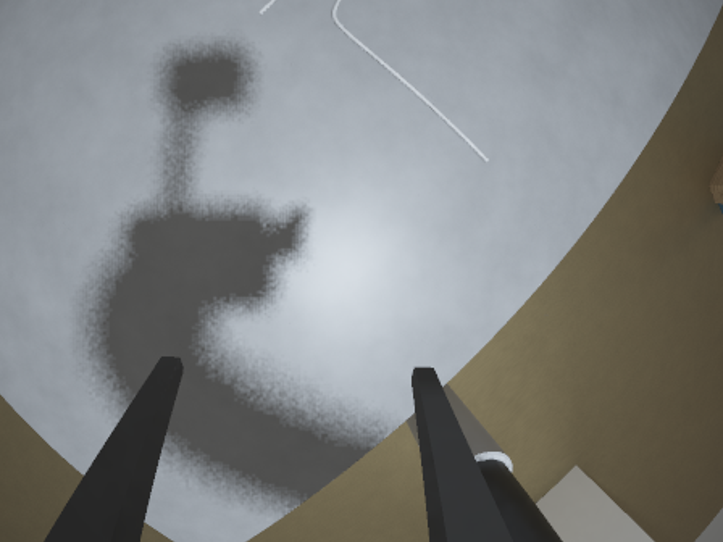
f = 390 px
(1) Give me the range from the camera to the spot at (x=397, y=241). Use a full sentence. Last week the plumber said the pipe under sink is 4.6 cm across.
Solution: The range from the camera to the spot at (x=397, y=241) is 35.6 cm.
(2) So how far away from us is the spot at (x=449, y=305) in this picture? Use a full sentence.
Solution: The distance between the lens and the spot at (x=449, y=305) is 37.6 cm.
